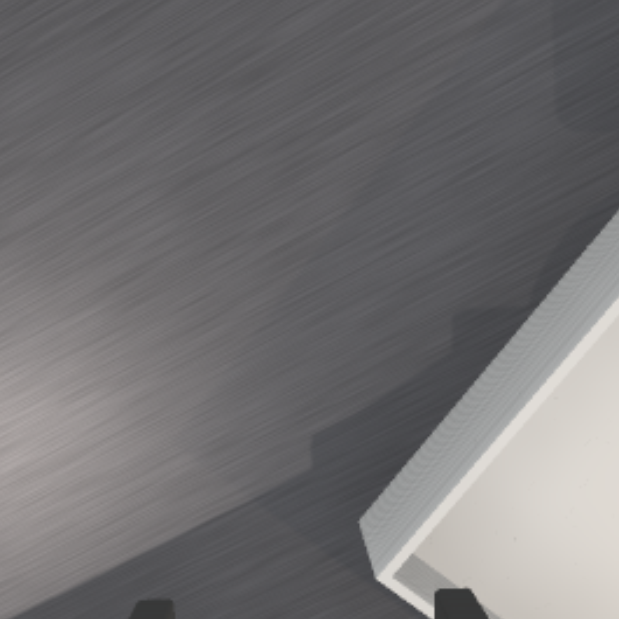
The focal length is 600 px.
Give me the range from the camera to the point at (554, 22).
16.4 cm
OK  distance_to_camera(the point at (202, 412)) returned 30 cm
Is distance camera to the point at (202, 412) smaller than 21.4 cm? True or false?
false
